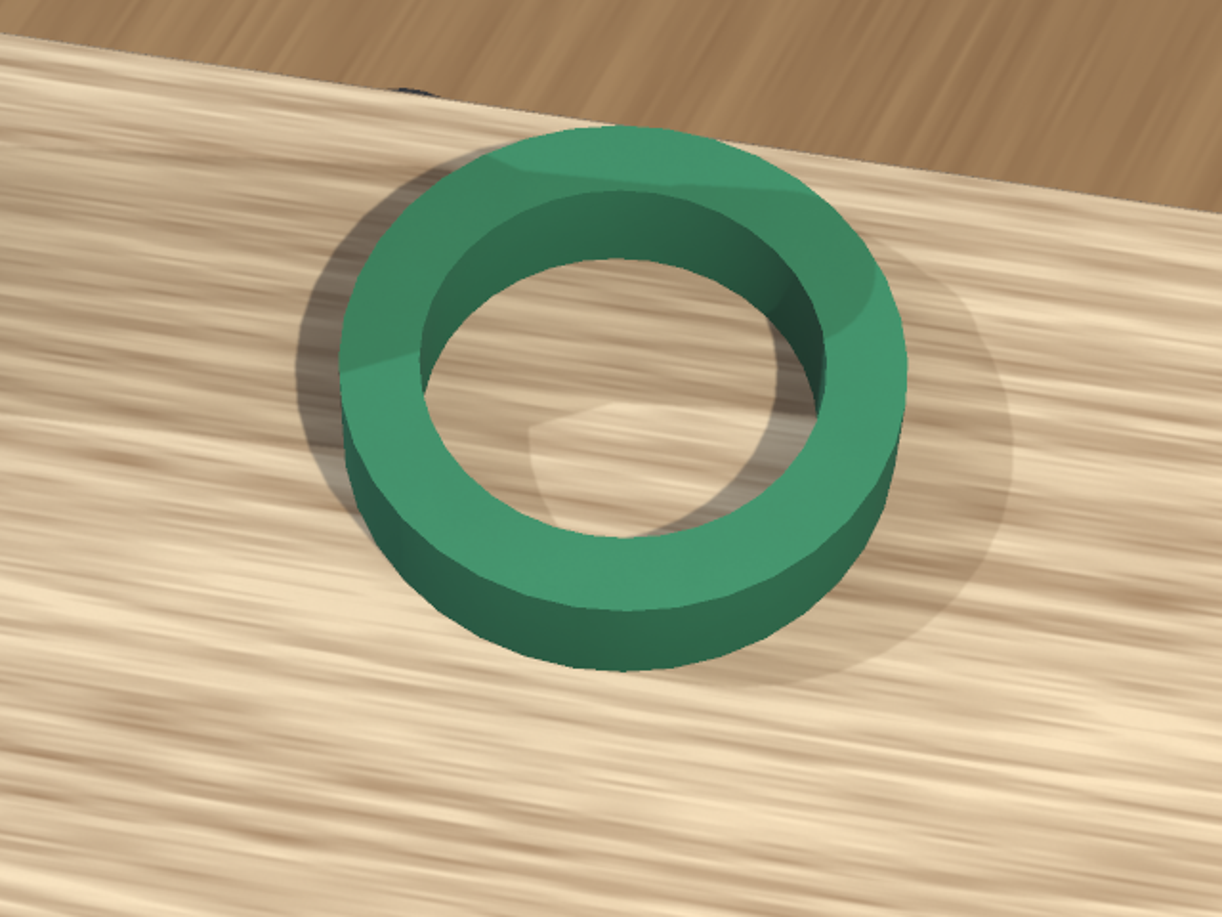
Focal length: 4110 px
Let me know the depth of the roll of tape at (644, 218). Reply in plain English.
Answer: About 79.4 centimeters from the camera.
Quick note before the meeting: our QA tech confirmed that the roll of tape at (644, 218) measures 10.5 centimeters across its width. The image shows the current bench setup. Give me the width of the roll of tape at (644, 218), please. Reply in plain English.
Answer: 10.5 centimeters
